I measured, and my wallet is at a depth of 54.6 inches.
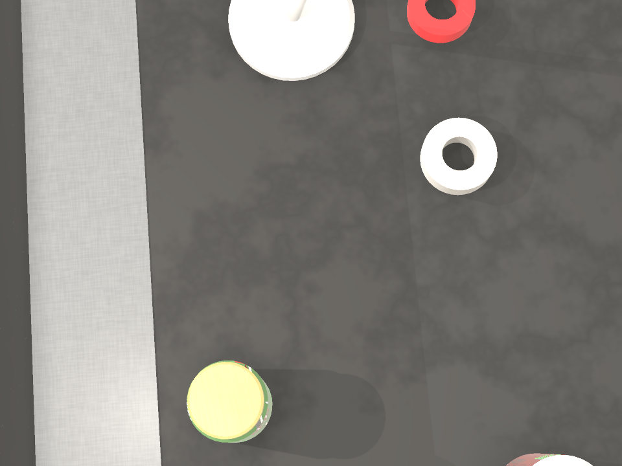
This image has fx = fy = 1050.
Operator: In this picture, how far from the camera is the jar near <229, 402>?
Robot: 32 inches.
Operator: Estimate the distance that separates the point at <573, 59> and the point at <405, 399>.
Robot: 14 inches.
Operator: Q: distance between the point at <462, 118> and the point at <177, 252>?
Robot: 11.3 inches.
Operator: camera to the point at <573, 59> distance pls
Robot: 38.8 inches.
